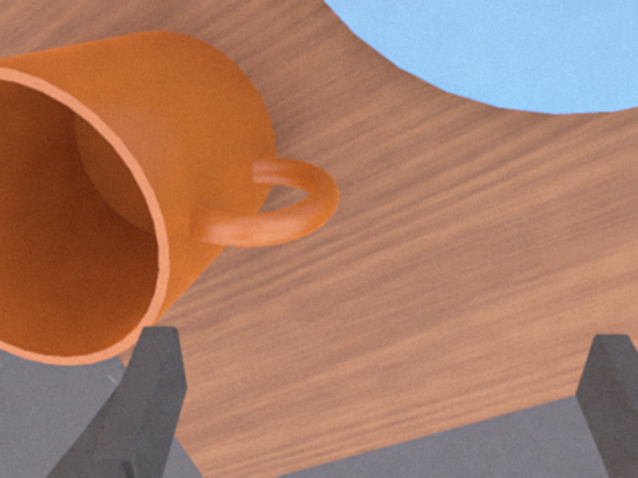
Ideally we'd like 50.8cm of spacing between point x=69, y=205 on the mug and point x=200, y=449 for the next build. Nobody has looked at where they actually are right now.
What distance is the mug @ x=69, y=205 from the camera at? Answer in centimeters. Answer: approximately 26cm
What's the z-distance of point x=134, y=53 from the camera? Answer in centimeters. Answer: approximately 20.2cm
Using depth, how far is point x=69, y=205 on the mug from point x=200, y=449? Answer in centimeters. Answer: approximately 15.1cm
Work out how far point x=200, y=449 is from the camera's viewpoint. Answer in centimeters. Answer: approximately 33.3cm
